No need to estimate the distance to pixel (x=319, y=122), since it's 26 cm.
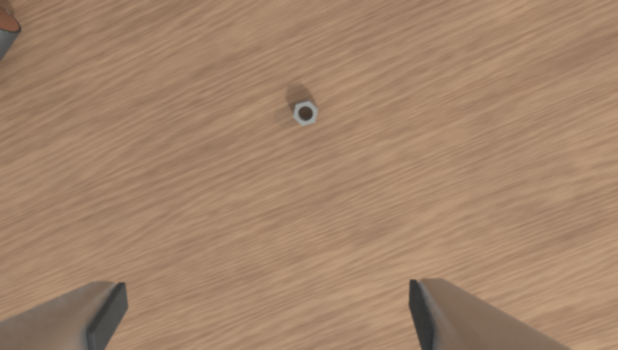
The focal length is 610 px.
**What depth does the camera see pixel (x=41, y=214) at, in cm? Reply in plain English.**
Depth: 27.5 cm.

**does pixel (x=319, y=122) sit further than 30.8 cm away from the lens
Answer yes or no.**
No.

